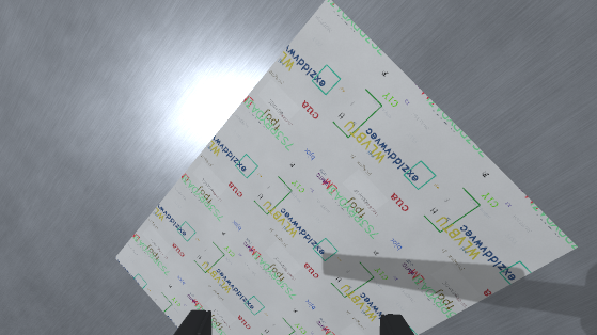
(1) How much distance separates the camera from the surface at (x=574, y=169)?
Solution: 16.3 cm or so.
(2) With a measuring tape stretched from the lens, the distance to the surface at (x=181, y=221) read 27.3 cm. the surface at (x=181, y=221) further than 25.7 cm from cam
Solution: yes
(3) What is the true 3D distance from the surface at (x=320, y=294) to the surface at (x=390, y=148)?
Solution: I get 13.7 cm.
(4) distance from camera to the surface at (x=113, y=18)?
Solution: It's 24.5 cm away.
